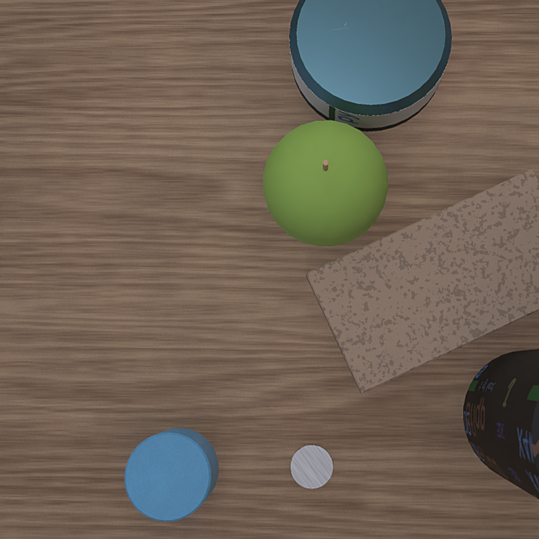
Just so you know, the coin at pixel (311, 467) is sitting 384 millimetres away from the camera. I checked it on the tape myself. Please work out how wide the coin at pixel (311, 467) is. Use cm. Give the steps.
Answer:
Distance ≈ 38.4 cm (your figure)
Edge pixels: (290, 466), (333, 466)
Span in pixels = 333 − 290 = 43 px
Focal length ≈ 740 px
Physical span = distance × span in pixels ÷ focal length = 38.4 × 43 ÷ 740 = 2.2 cm
